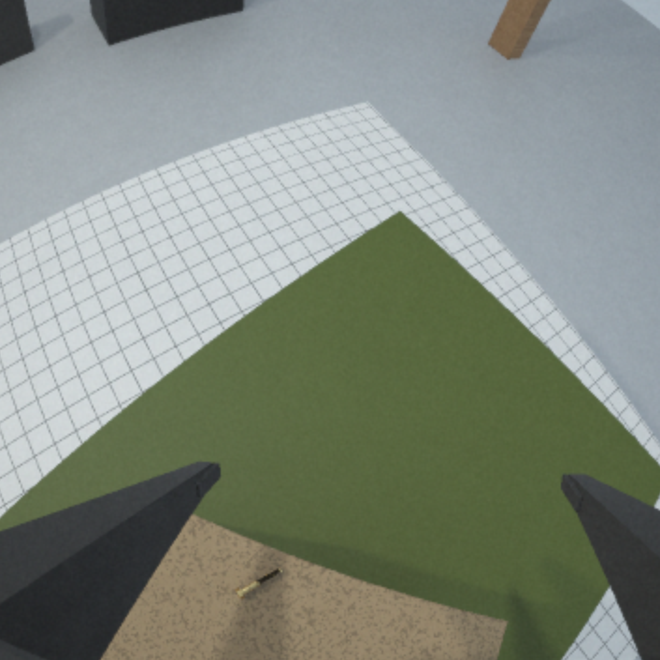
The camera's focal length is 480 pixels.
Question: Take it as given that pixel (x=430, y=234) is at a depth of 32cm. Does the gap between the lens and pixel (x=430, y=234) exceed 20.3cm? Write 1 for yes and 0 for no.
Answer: 1

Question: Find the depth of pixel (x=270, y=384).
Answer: 25.3cm

